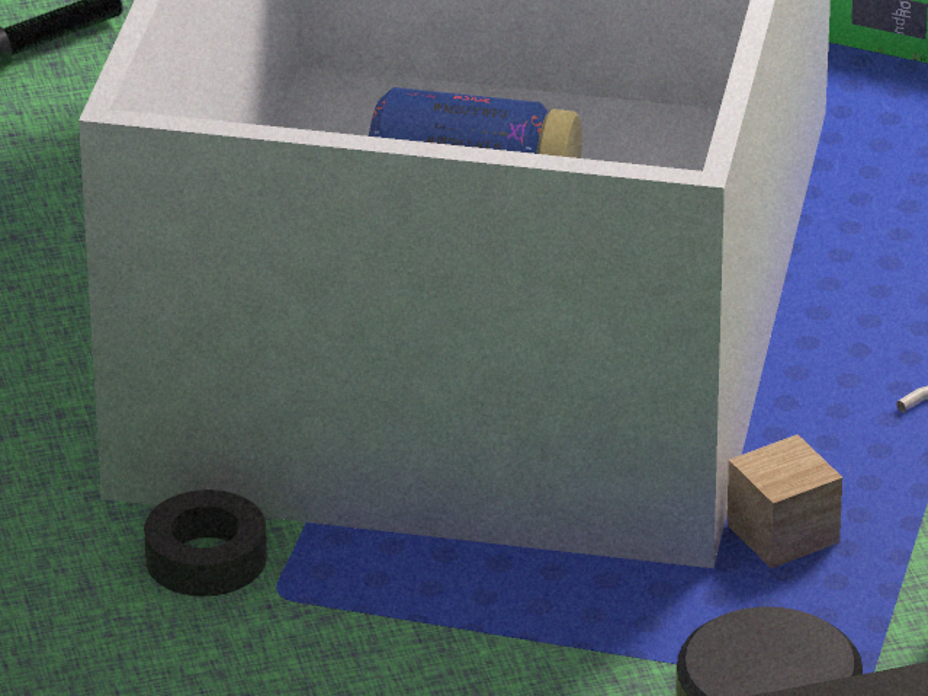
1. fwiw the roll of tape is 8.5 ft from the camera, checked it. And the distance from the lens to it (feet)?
8.5
